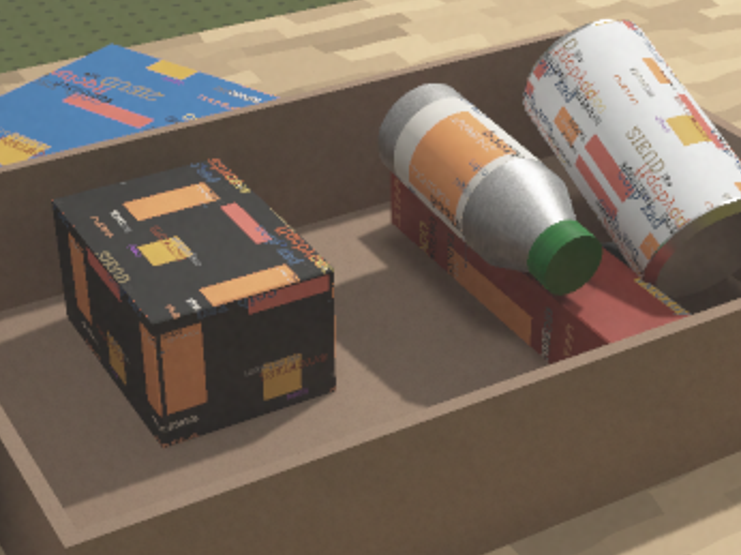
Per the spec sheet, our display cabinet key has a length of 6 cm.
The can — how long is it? about 13.2 cm
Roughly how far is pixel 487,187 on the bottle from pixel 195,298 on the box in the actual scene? about 13.8 cm
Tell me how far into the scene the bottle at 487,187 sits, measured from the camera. about 65.4 cm
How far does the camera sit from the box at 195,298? about 61 cm
